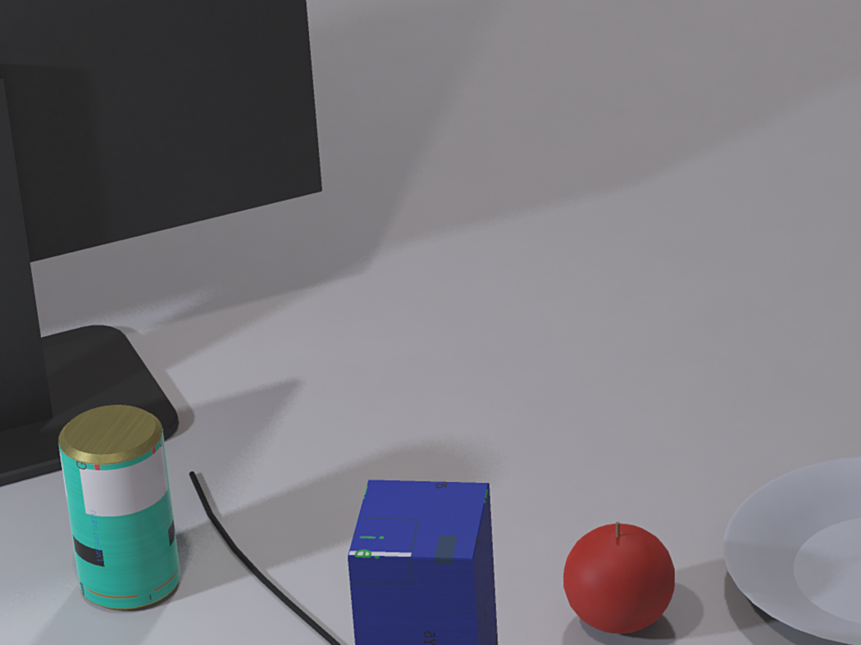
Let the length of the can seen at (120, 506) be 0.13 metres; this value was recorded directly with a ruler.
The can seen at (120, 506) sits 1.76 metres from the camera.
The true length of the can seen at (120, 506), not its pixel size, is 0.13 metres.
